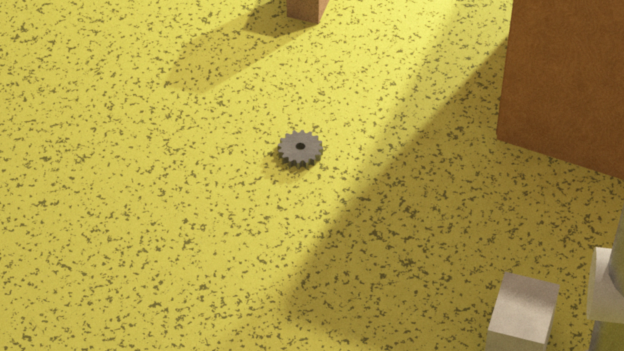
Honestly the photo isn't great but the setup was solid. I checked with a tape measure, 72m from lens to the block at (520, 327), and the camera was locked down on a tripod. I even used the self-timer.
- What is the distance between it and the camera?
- That 72m doesn't fit this picture. I'd estimate 1.67m.
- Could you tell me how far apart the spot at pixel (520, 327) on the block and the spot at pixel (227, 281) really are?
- 0.32m.
